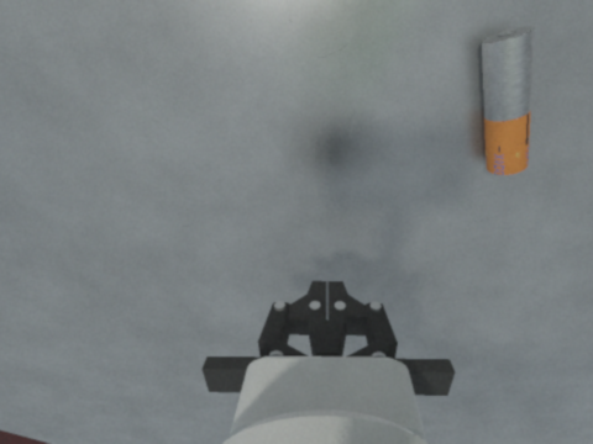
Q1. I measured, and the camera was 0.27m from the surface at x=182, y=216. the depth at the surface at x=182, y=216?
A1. 0.27m.

